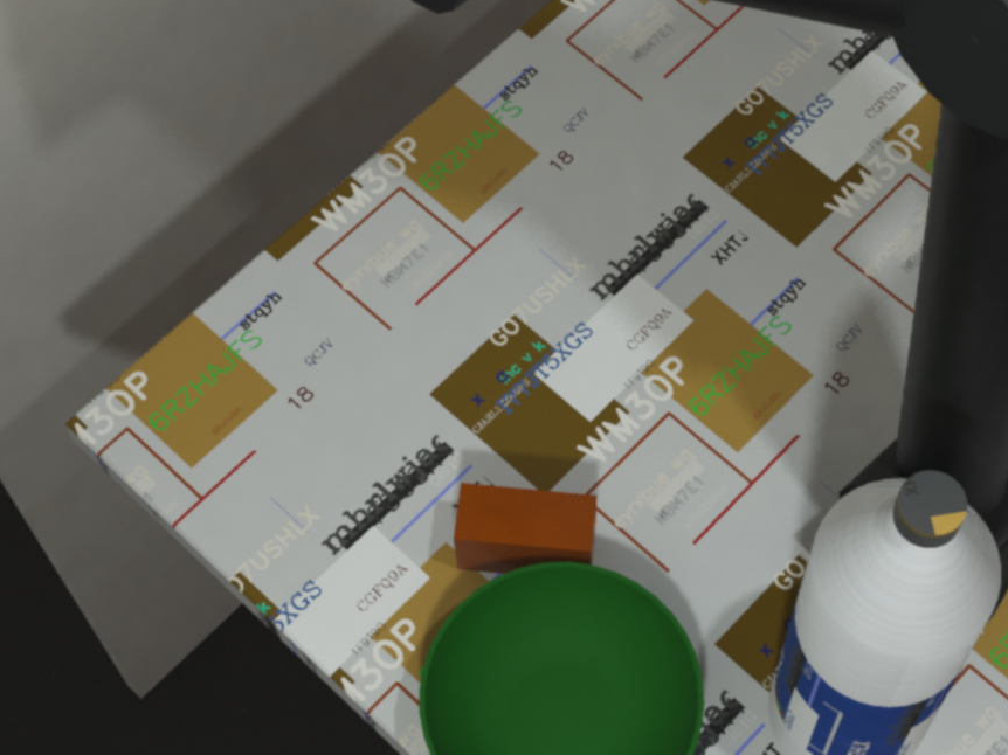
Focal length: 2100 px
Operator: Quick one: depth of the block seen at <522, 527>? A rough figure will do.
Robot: 118 cm
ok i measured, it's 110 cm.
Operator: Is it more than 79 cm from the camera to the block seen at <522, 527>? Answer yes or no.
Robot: Yes
